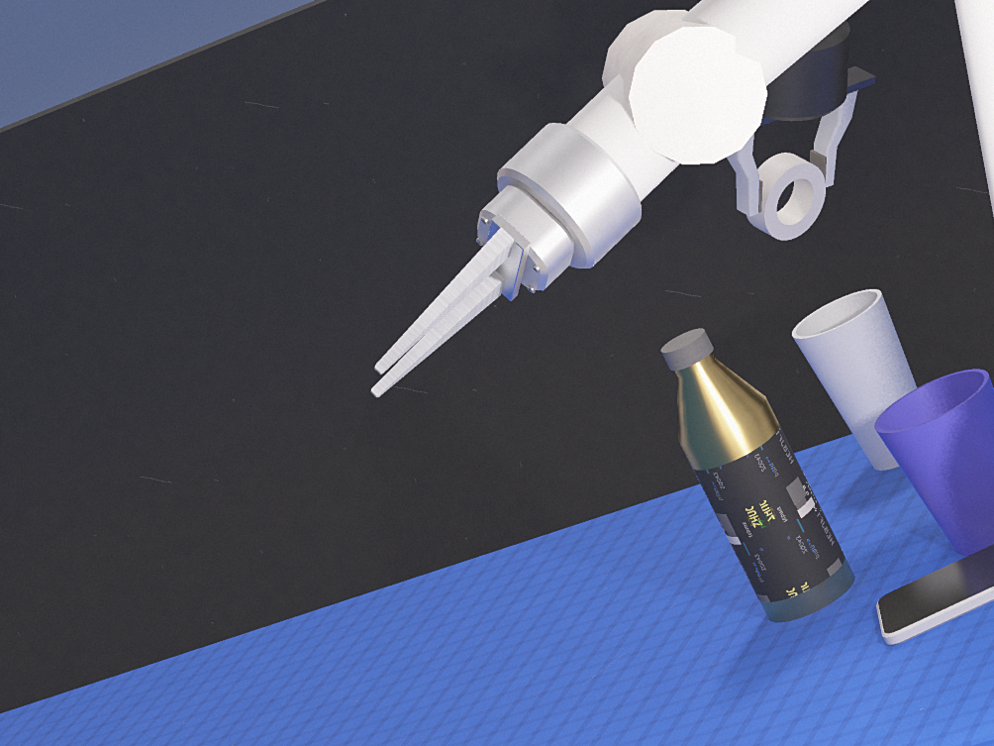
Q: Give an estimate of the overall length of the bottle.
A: Looks like 0.19 m.
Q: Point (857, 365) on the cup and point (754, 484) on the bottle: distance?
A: Somewhere around 0.21 m.
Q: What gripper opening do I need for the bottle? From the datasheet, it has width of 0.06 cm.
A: I think there's been a mix-up: it looks like 0.06 m, not 0.06 cm.
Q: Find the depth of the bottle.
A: Roughly 2.74 m.
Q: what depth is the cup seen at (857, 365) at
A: That's 2.93 m.
